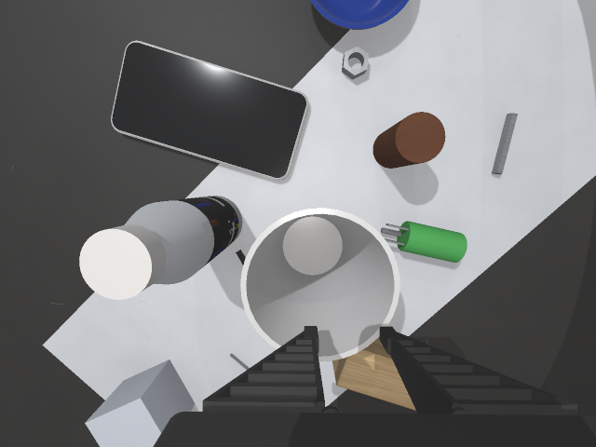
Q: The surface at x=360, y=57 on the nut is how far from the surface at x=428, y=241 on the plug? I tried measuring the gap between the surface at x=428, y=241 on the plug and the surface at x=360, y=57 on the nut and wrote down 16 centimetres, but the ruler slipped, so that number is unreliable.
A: 15.8 centimetres
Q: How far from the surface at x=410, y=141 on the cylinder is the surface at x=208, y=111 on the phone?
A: 16.1 centimetres
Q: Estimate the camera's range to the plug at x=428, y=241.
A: 23.1 centimetres
